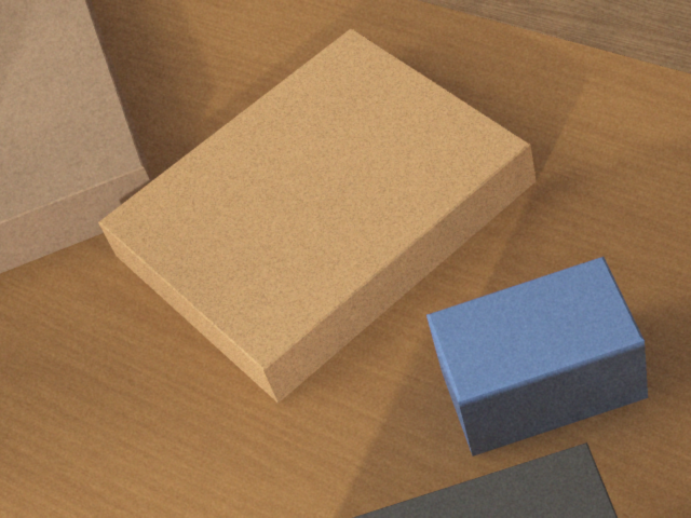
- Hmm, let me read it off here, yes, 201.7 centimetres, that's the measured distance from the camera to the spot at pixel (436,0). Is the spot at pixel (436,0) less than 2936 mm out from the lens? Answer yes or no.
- Yes
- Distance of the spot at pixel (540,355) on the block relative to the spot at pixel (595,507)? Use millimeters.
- 91 mm
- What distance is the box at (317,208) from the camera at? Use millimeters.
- Depth: 688 mm.
